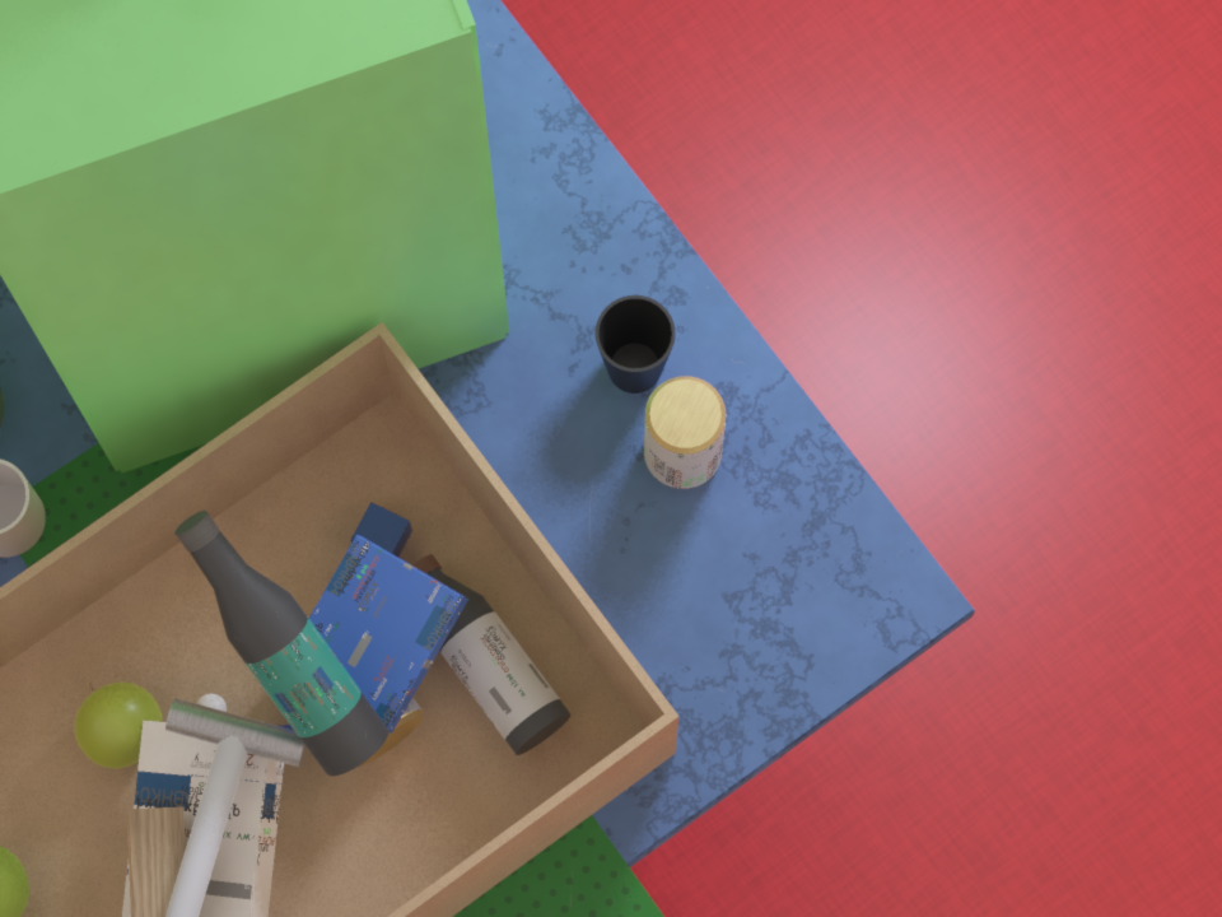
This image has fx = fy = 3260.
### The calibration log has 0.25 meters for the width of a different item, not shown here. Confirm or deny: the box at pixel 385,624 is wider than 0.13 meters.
no

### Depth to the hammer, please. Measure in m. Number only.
2.56

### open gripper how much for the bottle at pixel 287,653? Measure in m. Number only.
0.06

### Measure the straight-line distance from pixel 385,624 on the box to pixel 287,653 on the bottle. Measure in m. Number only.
0.13

